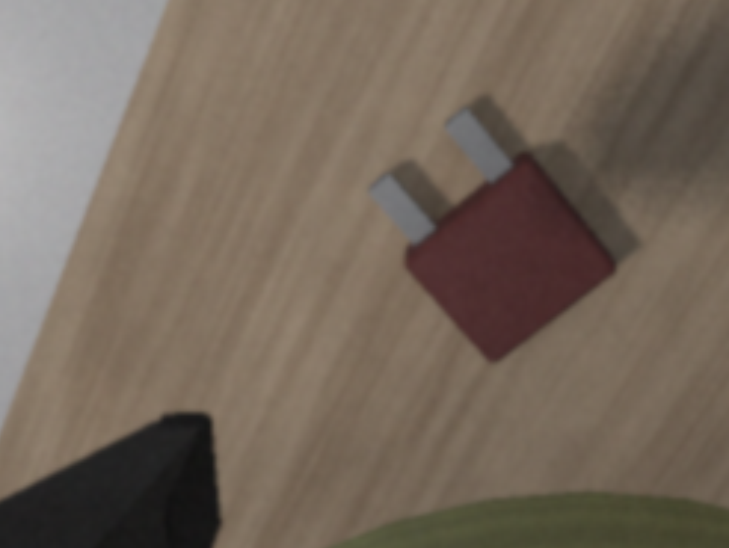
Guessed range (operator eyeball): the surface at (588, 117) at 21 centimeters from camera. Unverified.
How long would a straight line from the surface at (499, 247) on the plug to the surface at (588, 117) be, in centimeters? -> Looks like 3.6 centimeters.
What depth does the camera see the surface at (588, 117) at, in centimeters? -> The camera is 24 centimeters from the surface at (588, 117).
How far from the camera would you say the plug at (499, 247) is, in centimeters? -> It's 23.6 centimeters away.
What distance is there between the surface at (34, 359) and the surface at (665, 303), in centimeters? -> About 15.4 centimeters.
